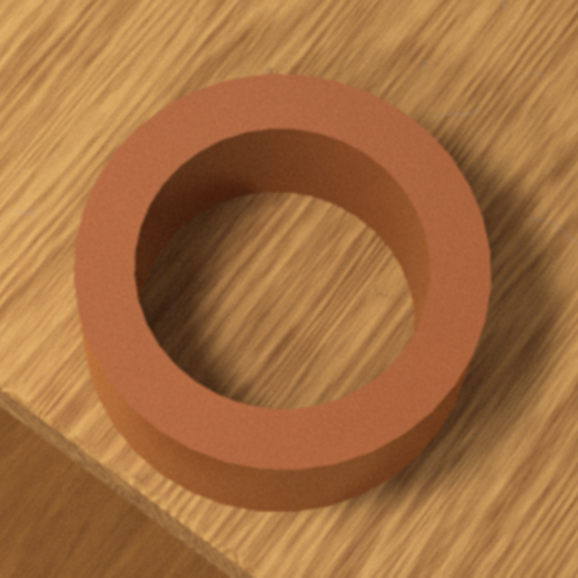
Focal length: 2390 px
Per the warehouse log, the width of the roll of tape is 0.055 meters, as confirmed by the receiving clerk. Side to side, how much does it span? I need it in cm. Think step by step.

Real size: about 5.5 cm (from the question)
There's nothing to calculate: the width is 5.5 cm.
